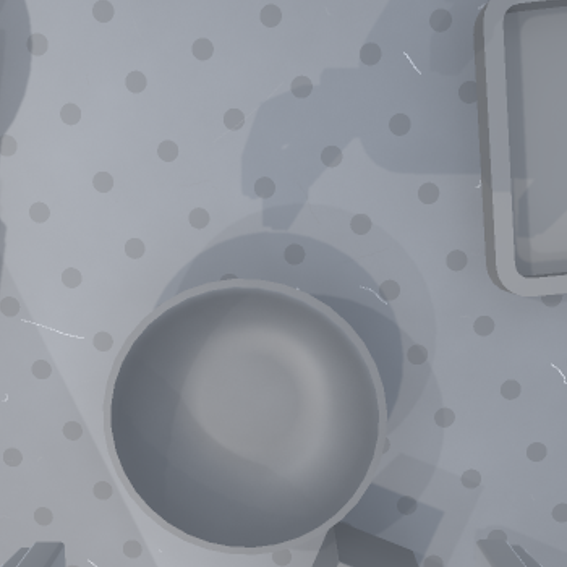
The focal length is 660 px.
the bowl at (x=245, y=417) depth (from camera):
10.8 inches
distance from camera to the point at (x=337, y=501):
10 inches
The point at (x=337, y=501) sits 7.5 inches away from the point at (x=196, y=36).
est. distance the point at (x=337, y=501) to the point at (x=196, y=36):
7.5 inches
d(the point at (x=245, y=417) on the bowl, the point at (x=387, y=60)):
6.1 inches
